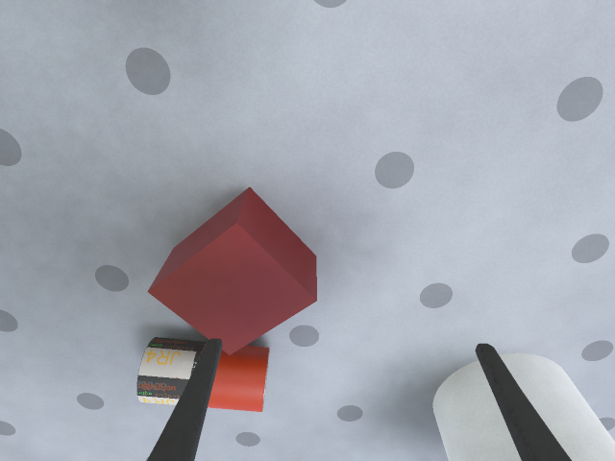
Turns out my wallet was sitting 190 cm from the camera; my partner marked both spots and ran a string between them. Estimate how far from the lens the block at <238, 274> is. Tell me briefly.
The camera is 11.8 cm from the block at <238, 274>.
